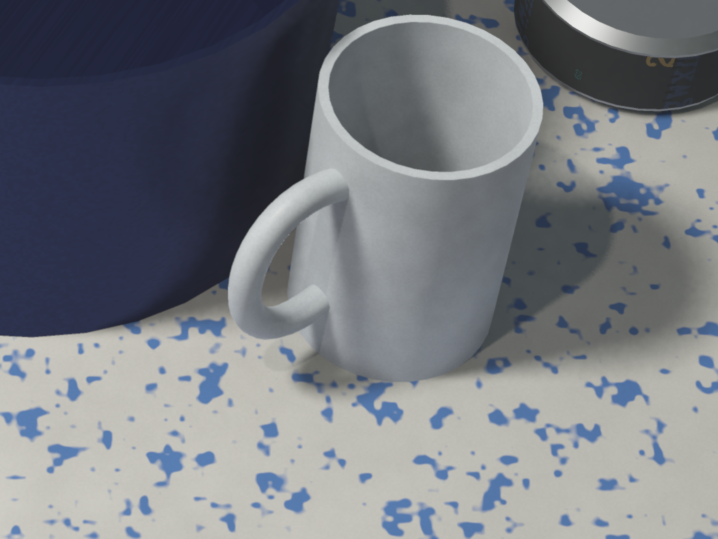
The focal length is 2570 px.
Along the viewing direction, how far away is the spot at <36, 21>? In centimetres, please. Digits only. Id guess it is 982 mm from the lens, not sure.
87.5
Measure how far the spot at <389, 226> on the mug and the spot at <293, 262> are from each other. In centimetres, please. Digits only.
6.4
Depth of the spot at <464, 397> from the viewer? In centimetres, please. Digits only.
79.8
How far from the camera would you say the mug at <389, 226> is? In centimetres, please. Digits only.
74.4
